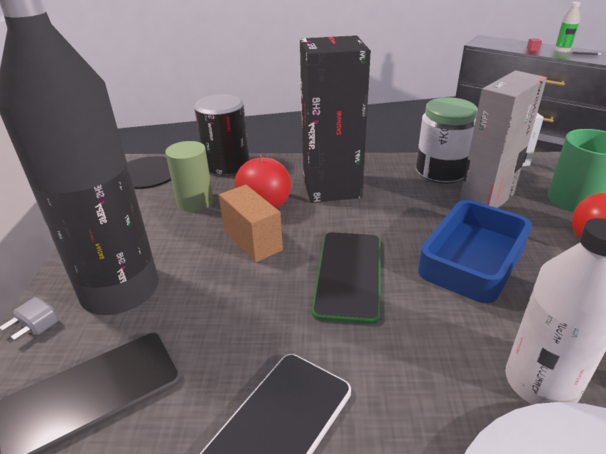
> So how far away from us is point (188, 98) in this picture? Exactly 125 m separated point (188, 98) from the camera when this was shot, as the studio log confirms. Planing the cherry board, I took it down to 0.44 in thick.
About 125 in, going by the photo. Is 125 m a typo?
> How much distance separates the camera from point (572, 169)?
25 in.
